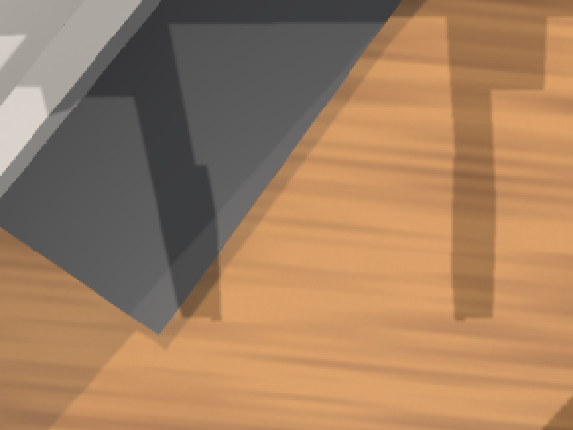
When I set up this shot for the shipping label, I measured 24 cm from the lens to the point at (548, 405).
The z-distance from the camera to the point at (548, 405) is 24 cm.
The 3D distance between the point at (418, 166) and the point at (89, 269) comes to 8.1 cm.
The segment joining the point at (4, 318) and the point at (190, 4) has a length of 8.7 cm.
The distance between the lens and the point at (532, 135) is 22.8 cm.
